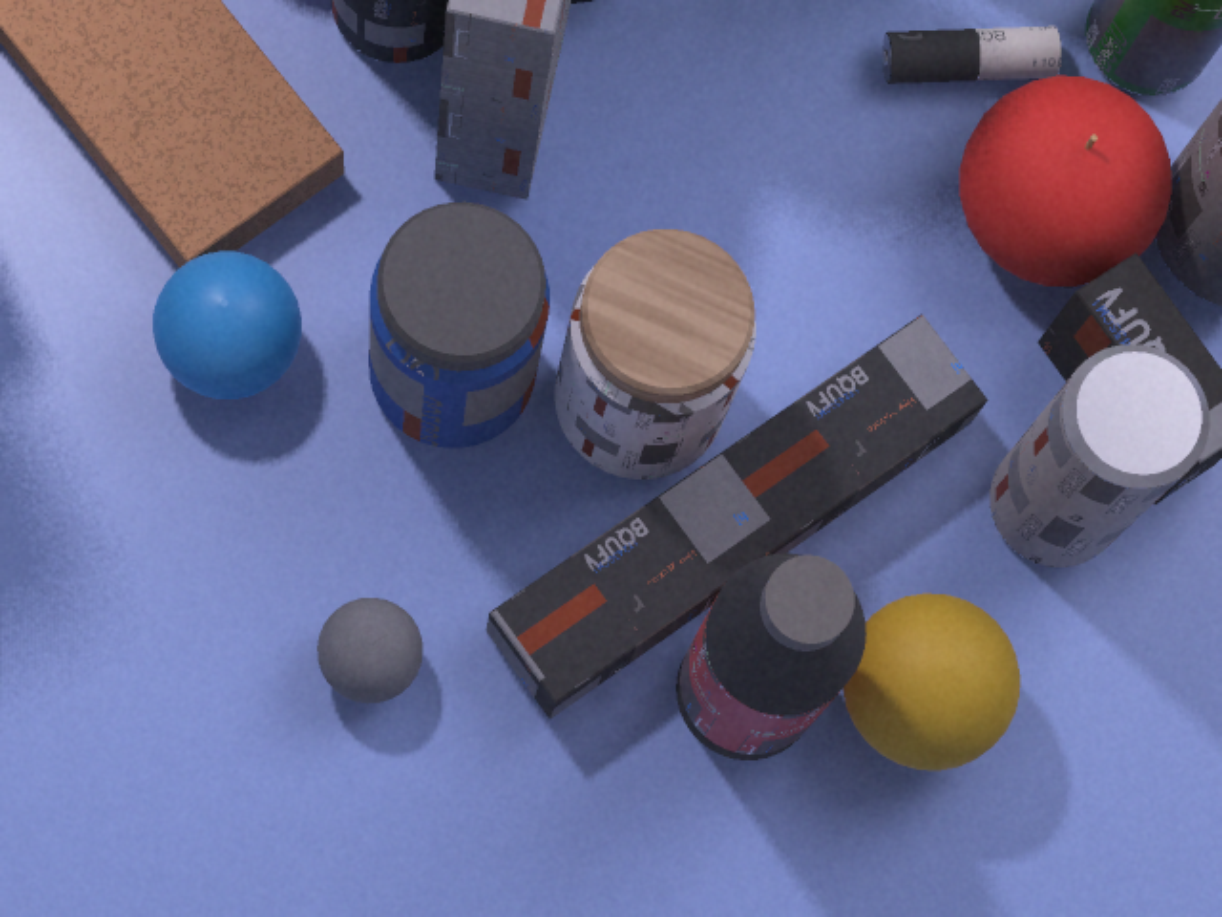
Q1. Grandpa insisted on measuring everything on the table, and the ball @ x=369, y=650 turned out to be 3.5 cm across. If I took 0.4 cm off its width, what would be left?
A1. It works out to 3.1 cm.

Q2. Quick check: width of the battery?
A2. 1.8 cm wide.

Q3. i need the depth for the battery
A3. That's 107.8 cm.

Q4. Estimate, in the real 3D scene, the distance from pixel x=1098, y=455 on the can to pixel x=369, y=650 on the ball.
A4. Straight line: 24.8 cm.

